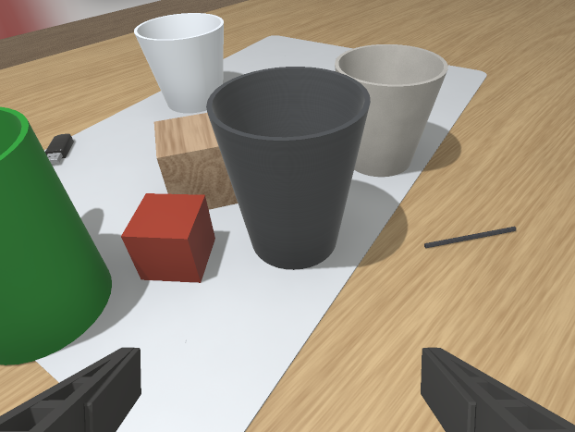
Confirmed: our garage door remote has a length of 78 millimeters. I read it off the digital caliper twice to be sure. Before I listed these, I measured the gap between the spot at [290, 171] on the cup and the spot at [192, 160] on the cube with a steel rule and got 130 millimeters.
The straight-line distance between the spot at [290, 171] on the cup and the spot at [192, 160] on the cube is 130 millimeters.
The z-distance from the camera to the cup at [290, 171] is 227 millimeters.
